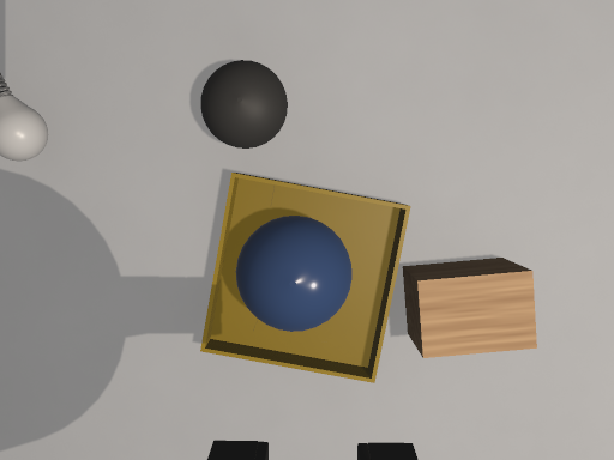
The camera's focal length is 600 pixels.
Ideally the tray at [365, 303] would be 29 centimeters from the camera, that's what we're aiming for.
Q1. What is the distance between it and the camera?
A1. It's 32.6 centimeters away.

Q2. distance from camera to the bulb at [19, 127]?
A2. Looks like 29.3 centimeters.

